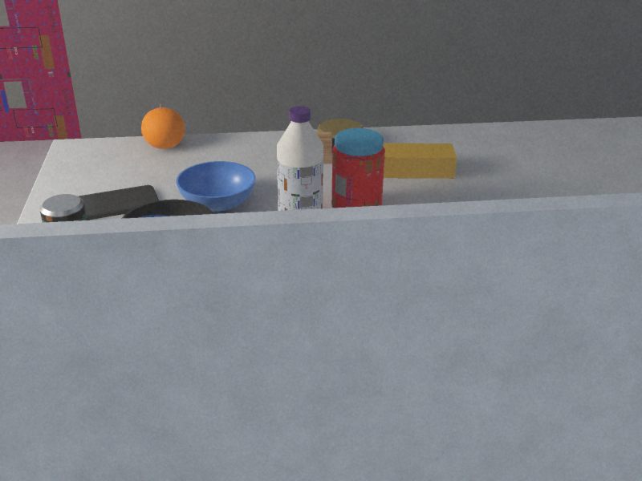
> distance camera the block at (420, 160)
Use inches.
50 in
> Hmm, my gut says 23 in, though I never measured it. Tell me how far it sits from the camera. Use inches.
50 in
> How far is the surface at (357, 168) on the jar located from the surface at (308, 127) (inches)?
4 in
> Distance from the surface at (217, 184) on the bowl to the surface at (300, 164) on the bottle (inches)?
9 in
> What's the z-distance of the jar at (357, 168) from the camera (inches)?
44 in
